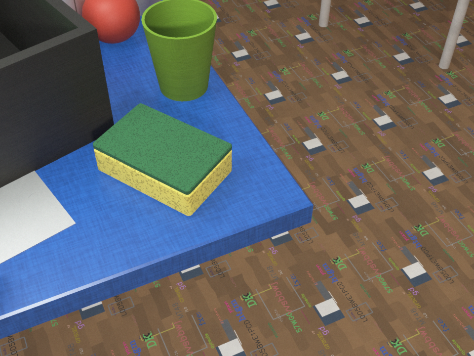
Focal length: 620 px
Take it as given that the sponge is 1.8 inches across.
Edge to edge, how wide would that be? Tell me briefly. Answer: The answer is 1.8 inches.
